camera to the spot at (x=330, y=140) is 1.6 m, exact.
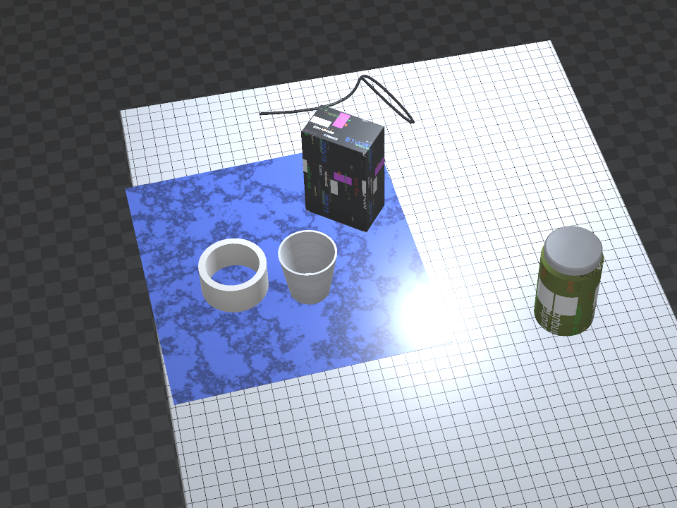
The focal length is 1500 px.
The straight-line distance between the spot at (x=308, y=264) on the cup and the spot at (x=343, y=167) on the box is 0.11 m.
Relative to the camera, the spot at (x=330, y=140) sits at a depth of 1.6 m.
